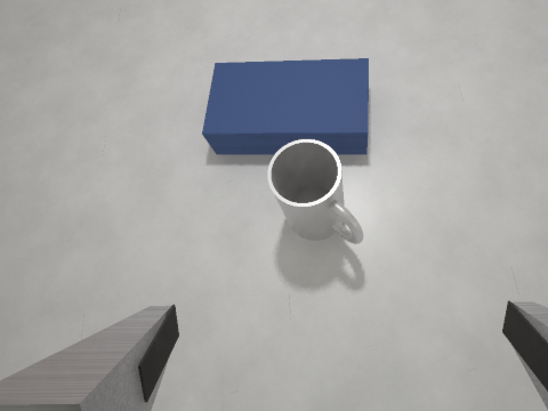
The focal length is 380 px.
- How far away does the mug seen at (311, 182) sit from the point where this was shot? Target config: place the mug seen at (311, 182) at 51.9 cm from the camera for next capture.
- Roughly 42.3 cm
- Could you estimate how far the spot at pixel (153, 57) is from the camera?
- Roughly 56.2 cm
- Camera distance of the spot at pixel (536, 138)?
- Roughly 40.8 cm
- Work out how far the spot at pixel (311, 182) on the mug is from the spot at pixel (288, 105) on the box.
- Roughly 9 cm
